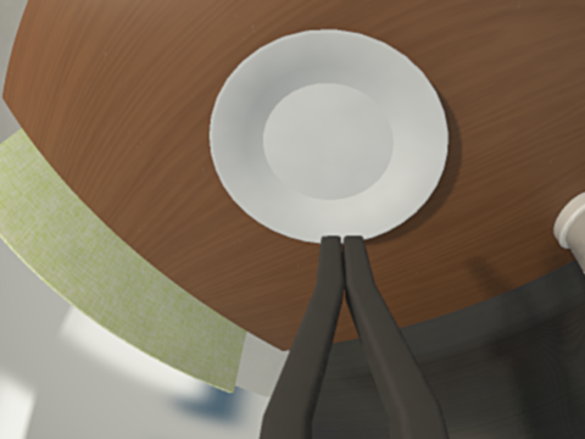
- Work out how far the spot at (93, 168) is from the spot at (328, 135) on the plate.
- It's about 30.4 cm.
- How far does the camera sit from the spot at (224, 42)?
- Maybe 17.8 cm.
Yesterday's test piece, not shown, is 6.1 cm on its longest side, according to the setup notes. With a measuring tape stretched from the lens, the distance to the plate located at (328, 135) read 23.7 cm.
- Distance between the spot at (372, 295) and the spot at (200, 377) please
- 66.7 cm
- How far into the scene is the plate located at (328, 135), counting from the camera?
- You said it's 23.7 cm.
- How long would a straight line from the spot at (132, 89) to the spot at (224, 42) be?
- It comes to 12 cm.
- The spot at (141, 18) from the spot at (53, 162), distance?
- 30.1 cm
